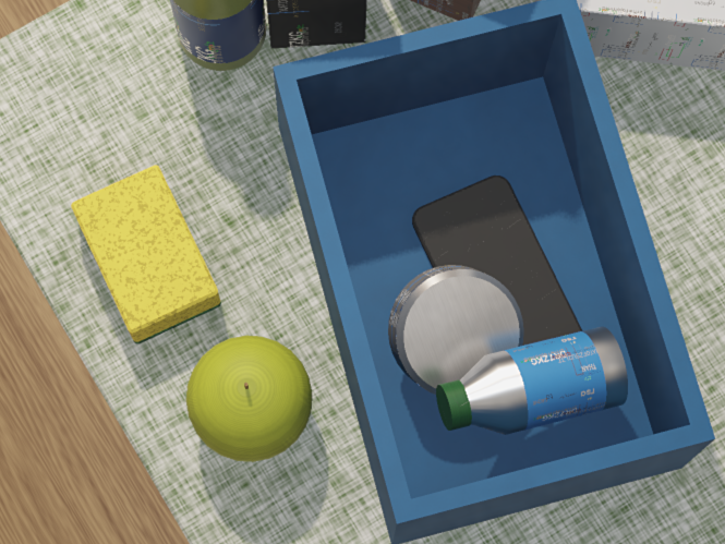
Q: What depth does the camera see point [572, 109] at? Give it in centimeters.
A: 128cm
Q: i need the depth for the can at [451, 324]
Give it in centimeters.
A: 124cm
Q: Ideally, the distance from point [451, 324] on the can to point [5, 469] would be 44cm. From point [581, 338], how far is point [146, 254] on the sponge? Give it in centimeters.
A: 29cm
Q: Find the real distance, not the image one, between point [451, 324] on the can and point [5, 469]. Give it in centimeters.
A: 89cm
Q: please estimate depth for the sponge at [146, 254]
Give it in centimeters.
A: 128cm
